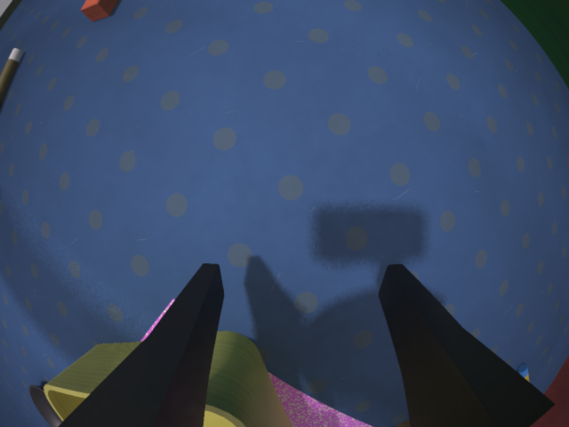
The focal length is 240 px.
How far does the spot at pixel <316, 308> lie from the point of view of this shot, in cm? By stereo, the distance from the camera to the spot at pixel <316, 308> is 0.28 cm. Roughly 12.8 cm. The 0.28 cm figure must have the wrong number or unit.
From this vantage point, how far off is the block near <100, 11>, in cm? 10.9 cm.
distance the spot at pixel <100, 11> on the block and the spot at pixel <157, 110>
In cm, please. 13.1 cm.
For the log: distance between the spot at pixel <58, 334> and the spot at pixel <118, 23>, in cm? 26.2 cm.
